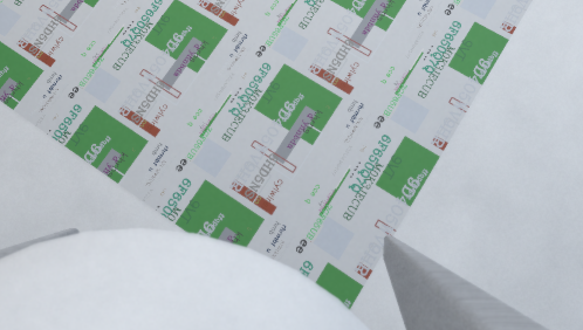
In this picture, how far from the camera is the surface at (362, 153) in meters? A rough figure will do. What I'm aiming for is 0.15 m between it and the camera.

0.2 m.

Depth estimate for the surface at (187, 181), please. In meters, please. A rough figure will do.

0.21 m.

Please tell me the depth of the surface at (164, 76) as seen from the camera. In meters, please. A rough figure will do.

0.21 m.

